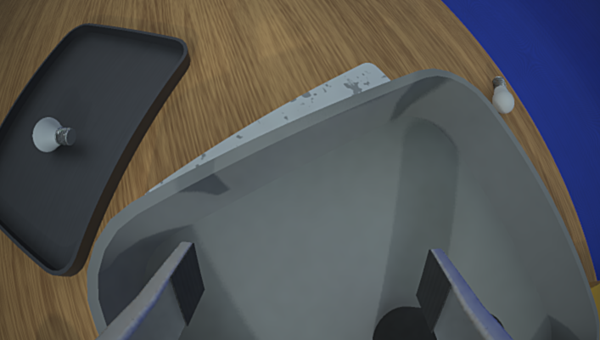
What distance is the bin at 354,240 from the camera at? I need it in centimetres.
~15.7cm
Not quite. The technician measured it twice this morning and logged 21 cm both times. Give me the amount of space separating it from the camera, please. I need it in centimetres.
21cm
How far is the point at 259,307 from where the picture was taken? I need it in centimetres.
~18.3cm
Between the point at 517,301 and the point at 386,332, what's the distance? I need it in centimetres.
~16.5cm
